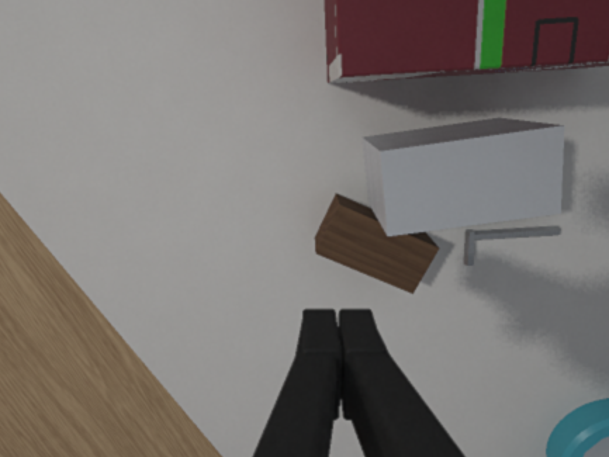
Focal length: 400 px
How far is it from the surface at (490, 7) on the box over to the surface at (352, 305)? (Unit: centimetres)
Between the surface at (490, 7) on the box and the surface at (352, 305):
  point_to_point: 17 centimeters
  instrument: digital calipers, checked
17
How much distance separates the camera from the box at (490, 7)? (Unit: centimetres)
12.1
